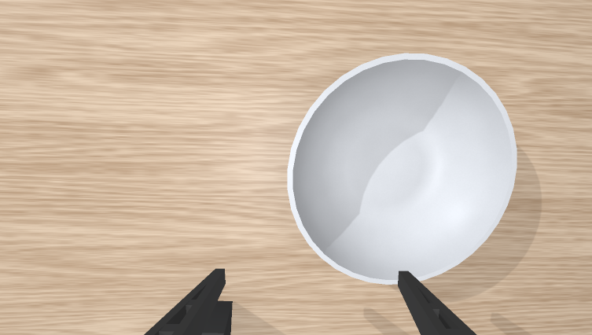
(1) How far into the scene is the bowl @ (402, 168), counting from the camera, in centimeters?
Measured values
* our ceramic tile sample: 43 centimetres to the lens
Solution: ~18.5 centimetres
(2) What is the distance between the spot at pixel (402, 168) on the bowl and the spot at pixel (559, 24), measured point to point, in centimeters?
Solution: ~13.4 centimetres
